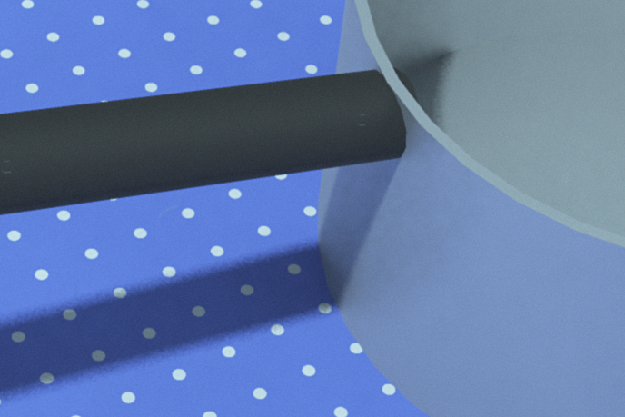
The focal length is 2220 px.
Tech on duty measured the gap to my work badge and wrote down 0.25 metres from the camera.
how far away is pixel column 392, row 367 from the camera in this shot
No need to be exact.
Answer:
0.58 metres
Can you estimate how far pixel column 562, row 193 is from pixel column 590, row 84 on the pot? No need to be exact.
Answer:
0.05 metres
